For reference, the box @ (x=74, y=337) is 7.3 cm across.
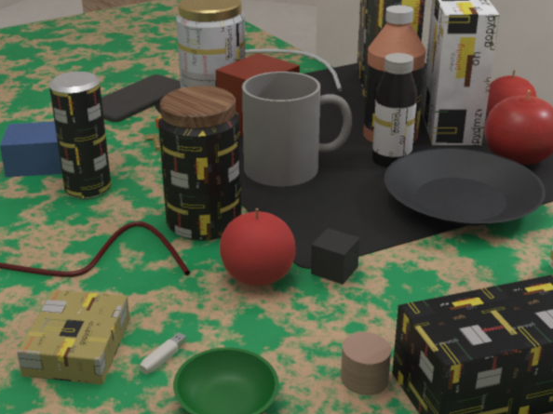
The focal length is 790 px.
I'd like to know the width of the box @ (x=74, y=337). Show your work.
Physical span ≈ 7.3 cm (from the question)
So the width is 7.3 cm.
